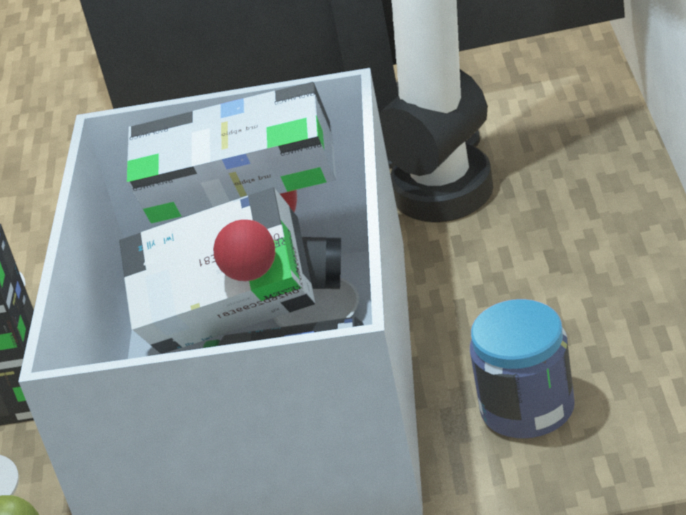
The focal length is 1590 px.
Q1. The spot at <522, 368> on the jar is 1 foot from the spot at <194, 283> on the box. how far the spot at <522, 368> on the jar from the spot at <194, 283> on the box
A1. 1 foot.

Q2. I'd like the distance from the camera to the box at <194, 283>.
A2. 4.7 feet.

